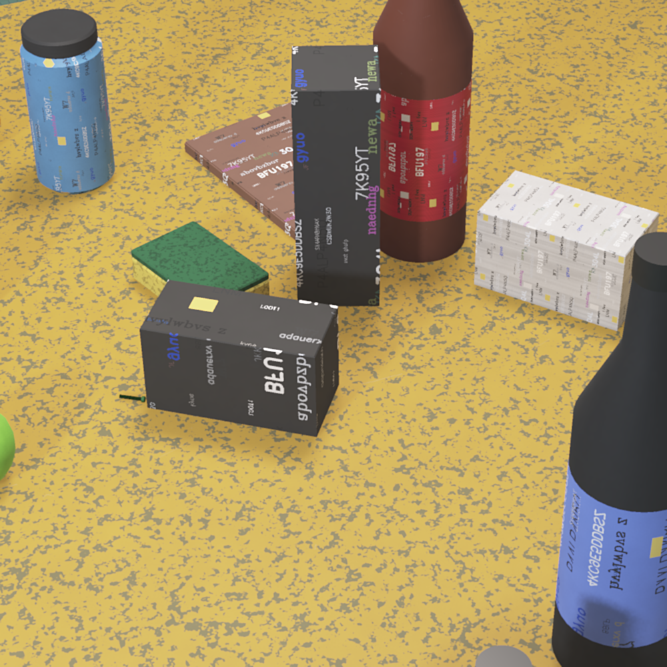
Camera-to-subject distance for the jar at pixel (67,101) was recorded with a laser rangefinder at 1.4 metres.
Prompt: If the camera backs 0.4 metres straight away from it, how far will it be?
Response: 1.8 metres

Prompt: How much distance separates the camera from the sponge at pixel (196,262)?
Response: approximately 1.336 metres

